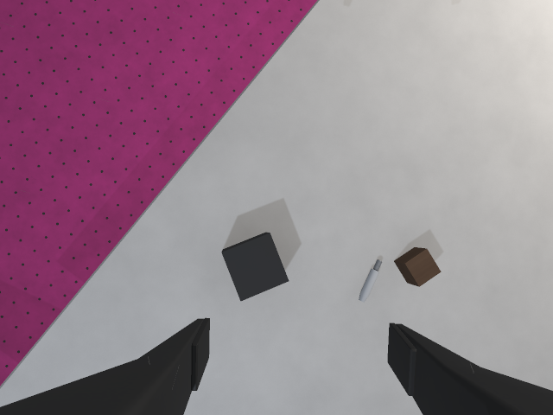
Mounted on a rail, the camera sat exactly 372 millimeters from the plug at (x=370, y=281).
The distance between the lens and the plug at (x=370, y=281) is 372 millimeters.
